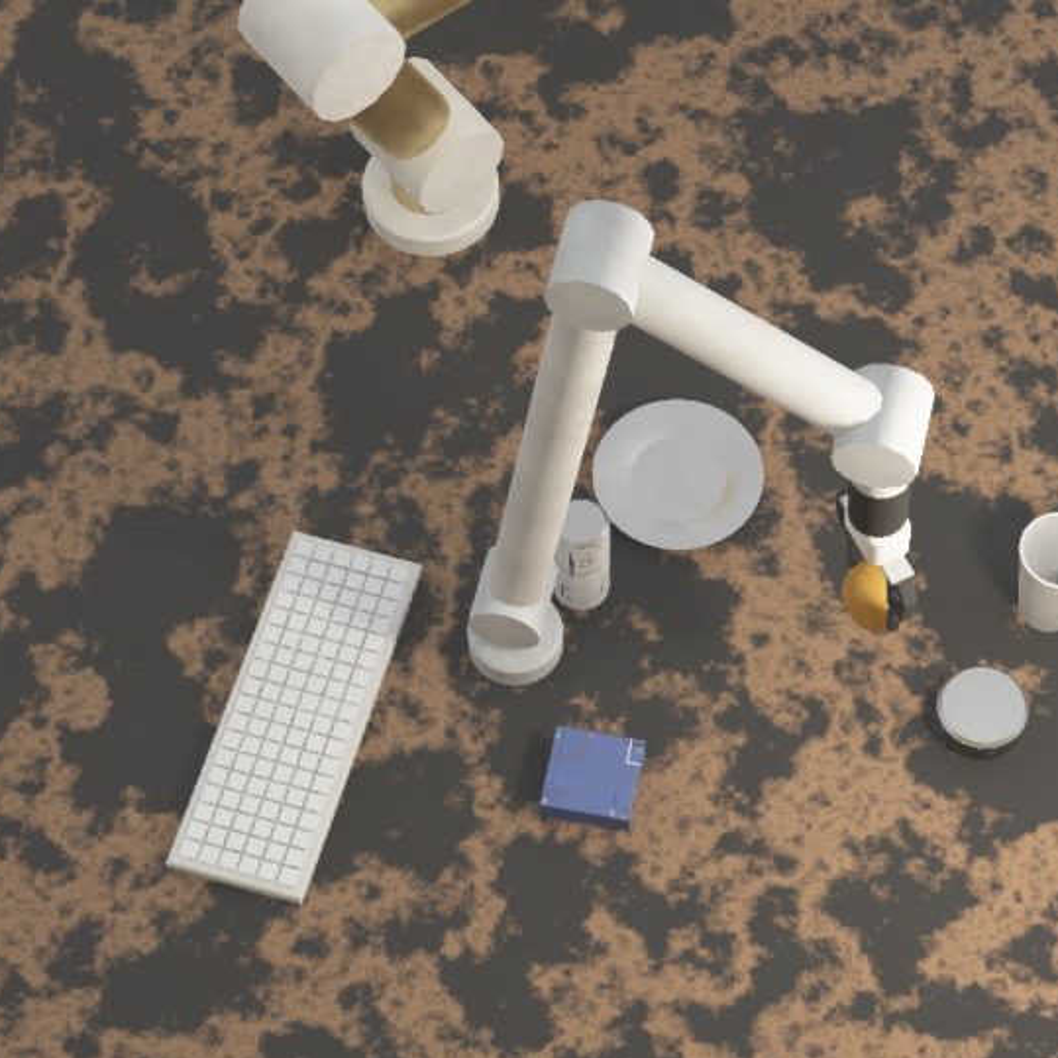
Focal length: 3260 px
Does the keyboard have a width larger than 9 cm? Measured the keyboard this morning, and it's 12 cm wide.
Yes
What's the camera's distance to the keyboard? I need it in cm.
280
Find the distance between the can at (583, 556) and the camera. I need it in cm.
277
